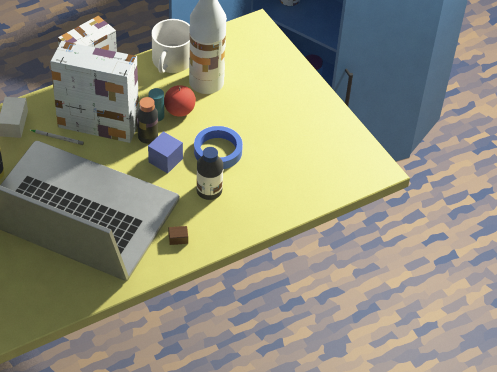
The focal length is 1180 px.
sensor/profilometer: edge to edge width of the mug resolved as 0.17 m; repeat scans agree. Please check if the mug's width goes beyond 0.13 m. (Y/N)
Y
